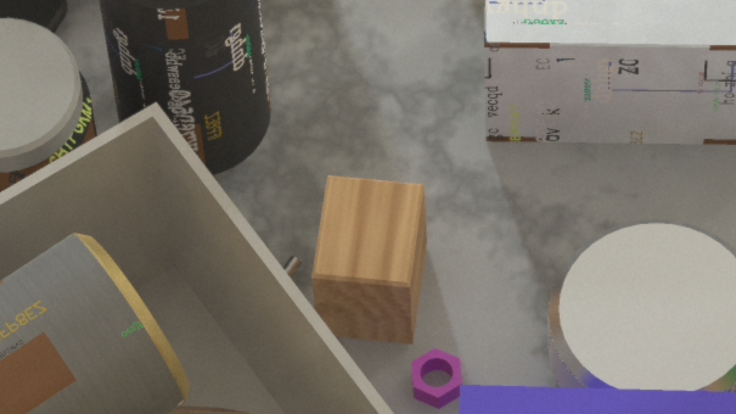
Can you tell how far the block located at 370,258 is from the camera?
The block located at 370,258 sits about 1.7 m away.
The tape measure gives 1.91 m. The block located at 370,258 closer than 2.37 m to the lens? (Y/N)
Y
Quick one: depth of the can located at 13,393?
1.75 m from the camera.
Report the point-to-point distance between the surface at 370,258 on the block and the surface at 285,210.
Straight line: 0.09 m.
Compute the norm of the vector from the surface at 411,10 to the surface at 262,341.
It comes to 0.22 m.
